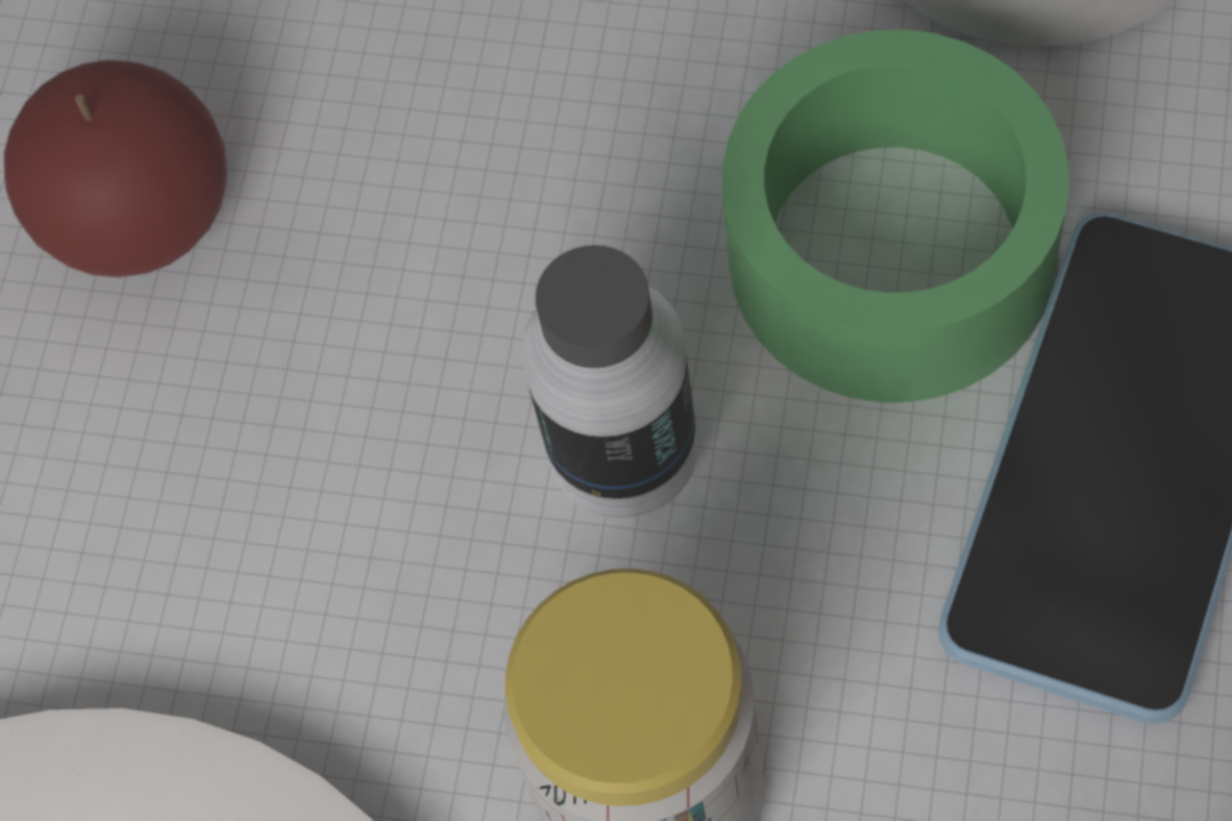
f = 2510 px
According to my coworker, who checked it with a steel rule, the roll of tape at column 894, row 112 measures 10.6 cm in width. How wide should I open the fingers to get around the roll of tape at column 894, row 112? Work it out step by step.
Physical size = 10.6 cm (as stated)
No estimate is needed, so the answer is 10.6 cm.
